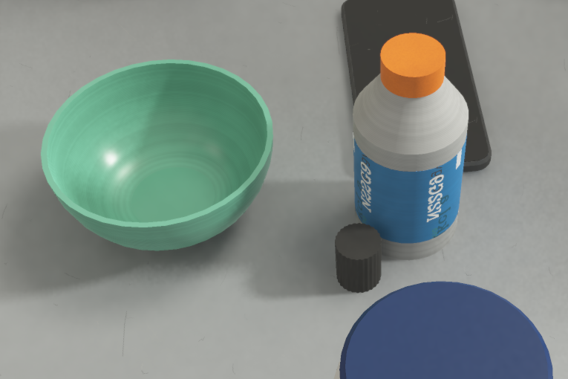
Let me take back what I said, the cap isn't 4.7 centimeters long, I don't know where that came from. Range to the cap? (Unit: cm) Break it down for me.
Physical size ≈ 3.7 cm
Endpoints: (358, 223), (358, 292)
Size in the image = 292 - 223 = 69 px
Focal length ≈ 980 px
Depth = focal length * physical size / size in the image = 980 * 3.7 / 69 = 52.6 cm
